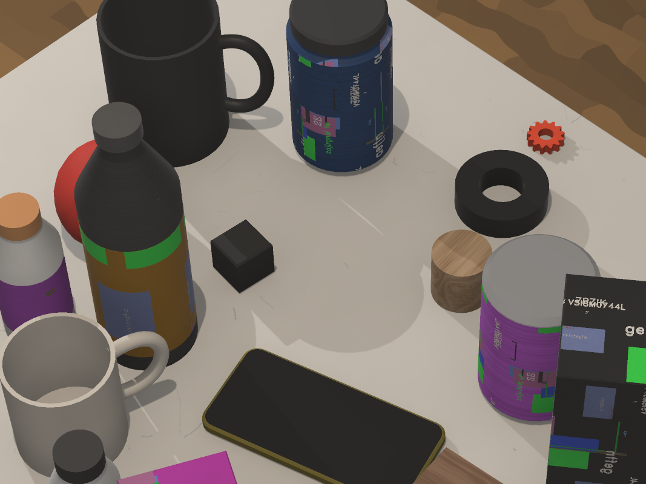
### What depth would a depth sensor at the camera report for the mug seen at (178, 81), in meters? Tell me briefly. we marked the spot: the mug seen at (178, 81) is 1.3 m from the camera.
That's given as 1.3 m.

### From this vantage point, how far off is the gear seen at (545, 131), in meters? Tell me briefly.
It's 1.36 m away.

